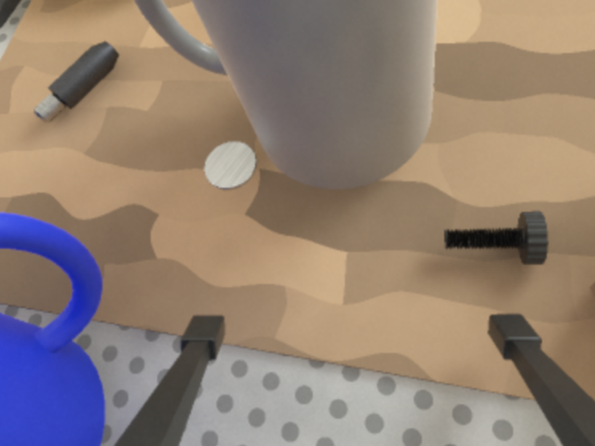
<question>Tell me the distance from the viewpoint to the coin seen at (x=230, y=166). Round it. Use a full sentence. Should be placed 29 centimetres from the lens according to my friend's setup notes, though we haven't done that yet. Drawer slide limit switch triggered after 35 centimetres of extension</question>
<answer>The depth of the coin seen at (x=230, y=166) is 24 centimetres.</answer>
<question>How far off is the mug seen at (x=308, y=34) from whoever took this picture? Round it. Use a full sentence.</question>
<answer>The range from the camera to the mug seen at (x=308, y=34) is 14 centimetres.</answer>
